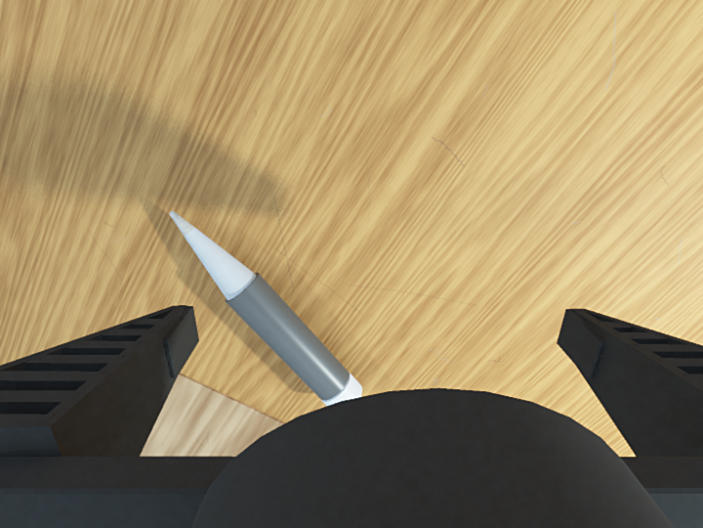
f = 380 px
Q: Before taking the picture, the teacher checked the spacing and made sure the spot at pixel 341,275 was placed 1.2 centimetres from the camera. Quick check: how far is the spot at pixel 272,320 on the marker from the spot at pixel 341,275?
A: 3.6 centimetres
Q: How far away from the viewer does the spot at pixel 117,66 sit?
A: 13.8 centimetres
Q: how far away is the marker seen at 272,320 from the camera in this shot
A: 16 centimetres
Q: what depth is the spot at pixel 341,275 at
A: That 1.2 centimetres doesn't fit this picture. I'd estimate 17 centimetres.
